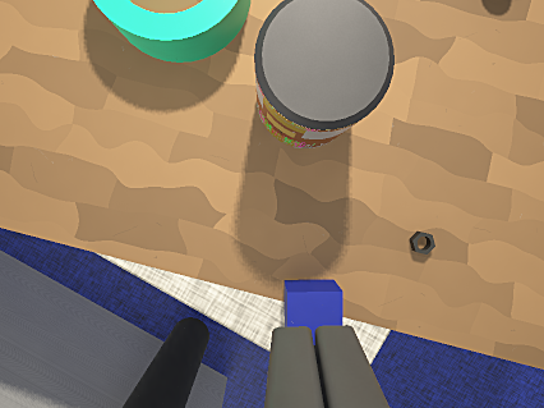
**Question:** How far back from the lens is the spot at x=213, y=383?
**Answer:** 95.2 centimeters.

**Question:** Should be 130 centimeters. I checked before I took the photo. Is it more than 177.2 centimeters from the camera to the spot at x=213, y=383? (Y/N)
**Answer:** N.

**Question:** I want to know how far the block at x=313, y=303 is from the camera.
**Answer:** 39.7 centimeters.

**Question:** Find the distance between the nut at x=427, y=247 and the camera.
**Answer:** 44.5 centimeters.

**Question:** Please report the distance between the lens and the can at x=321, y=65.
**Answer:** 29.3 centimeters.

